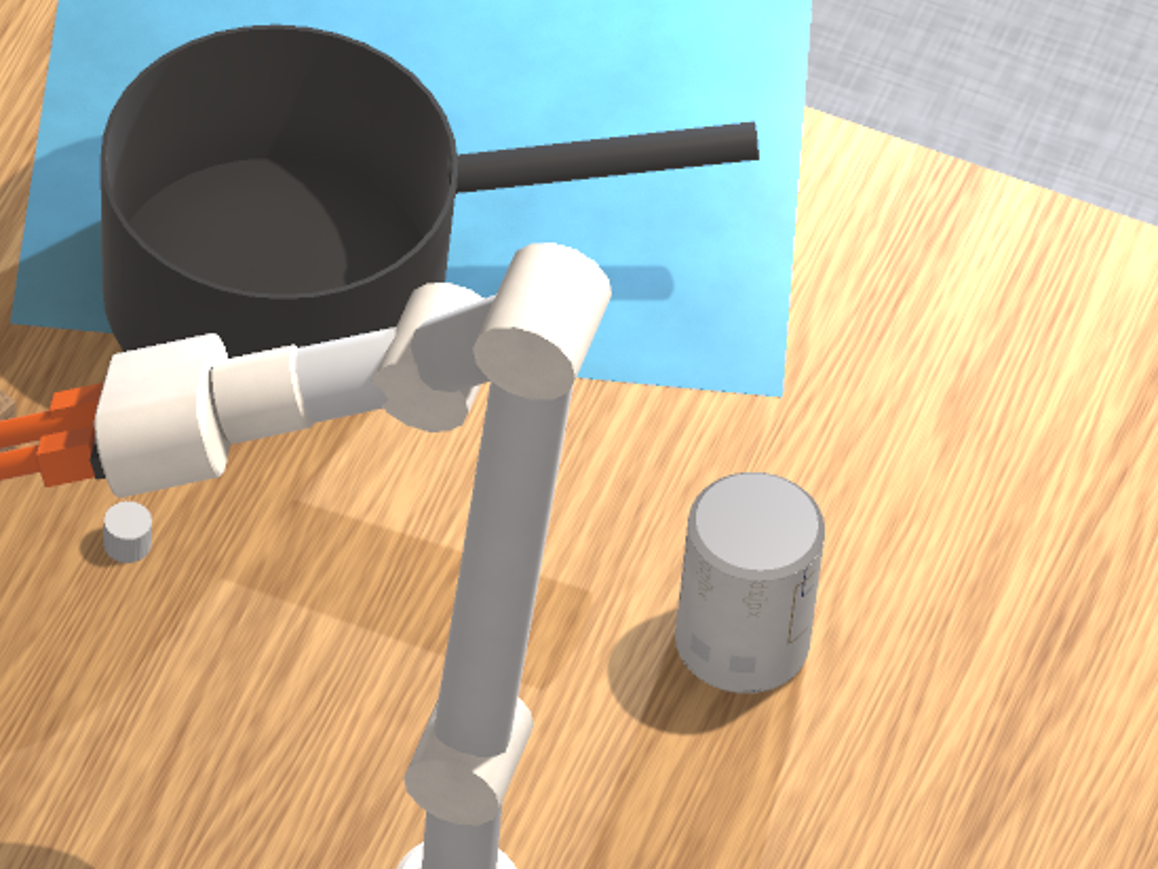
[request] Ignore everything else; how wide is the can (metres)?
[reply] I'd estimate 0.07 m.
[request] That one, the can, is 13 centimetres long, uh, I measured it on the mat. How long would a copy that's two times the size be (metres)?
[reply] It works out to 0.26 m.
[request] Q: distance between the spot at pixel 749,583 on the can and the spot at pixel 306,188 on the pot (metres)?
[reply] Straight line: 0.46 m.
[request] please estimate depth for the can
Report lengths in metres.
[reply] That's 4.79 m.
